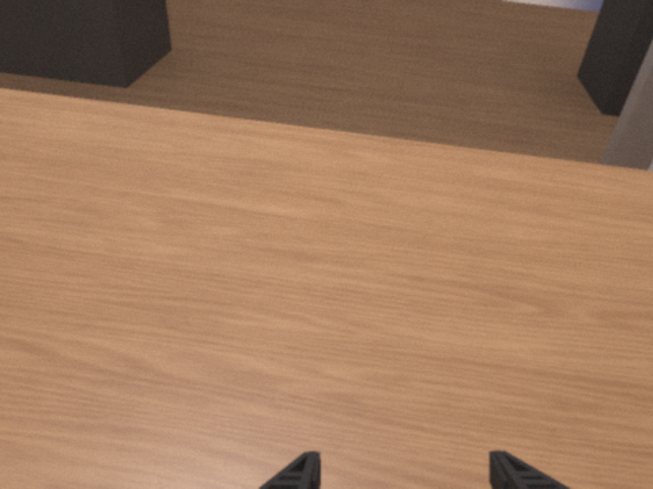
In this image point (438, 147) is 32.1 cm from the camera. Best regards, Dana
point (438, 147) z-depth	32.1 cm
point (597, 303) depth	21.8 cm
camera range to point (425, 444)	16.3 cm
